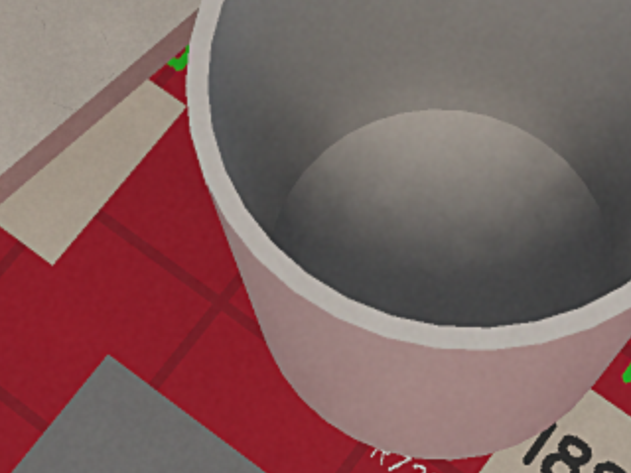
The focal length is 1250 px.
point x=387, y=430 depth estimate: 22.8 cm
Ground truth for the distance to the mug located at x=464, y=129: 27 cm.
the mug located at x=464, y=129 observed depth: 27 cm
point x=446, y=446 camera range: 23.5 cm
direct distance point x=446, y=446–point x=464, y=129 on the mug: 7.2 cm
